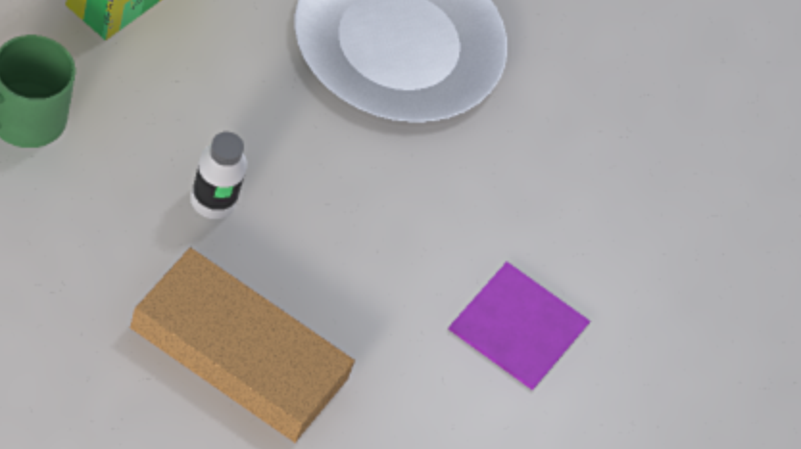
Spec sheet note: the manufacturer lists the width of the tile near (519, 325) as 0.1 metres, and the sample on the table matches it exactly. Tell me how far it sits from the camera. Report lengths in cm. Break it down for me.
Physical span ≈ 10.0 cm (as stated)
Edge pixels: (477, 294), (562, 356)
Span in the image = √((562 - 477)² + (356 - 294)²) = 105 px
Focal length ≈ 2720 px
Depth = focal length × physical span / span in the image = 2720 × 10.0 / 105 = 259.0 cm
